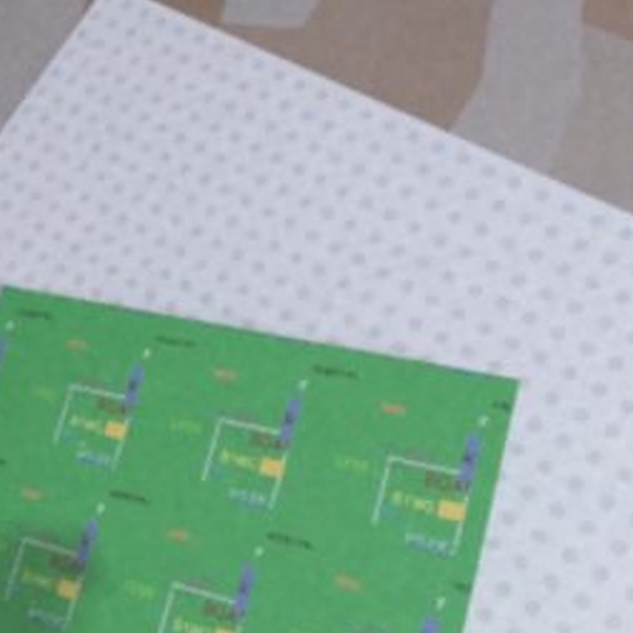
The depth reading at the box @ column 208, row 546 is 18.5 centimeters.
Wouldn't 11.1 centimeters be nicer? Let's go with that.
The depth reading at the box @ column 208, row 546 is 18.5 centimeters.
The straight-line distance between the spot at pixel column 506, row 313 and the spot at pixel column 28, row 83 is 21.3 centimeters.
